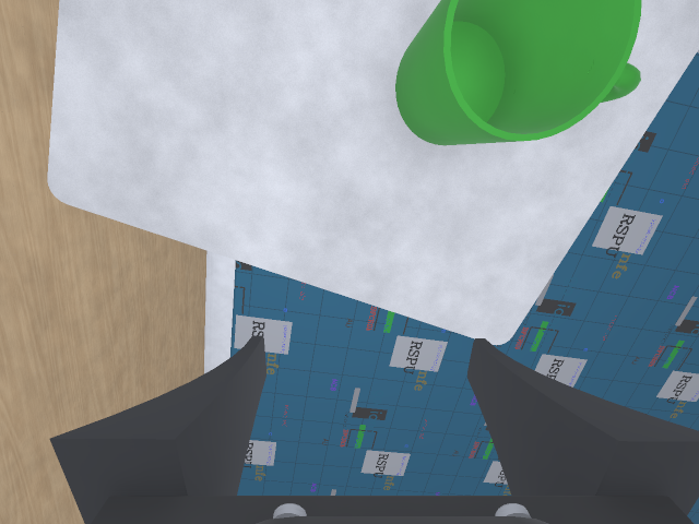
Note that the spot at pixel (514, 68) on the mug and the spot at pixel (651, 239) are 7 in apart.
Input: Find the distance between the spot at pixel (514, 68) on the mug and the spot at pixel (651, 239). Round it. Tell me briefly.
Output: Based on your figure, 7 in.
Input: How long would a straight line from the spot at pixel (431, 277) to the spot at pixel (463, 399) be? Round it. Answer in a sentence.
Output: I get 5 in.
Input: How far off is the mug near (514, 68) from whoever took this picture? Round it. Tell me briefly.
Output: 7 in.
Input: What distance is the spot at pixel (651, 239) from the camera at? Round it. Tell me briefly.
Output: 9 in from the camera.
